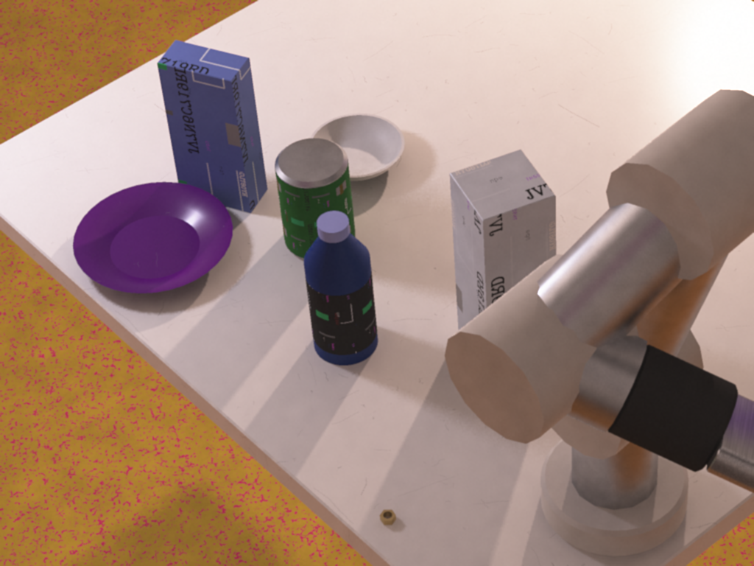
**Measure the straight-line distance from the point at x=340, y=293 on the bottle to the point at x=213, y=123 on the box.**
Straight line: 0.27 m.

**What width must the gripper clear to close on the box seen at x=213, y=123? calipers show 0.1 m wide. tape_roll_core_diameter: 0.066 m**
The stated value is 0.1 m.

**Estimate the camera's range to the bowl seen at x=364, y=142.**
The depth is 2.43 m.

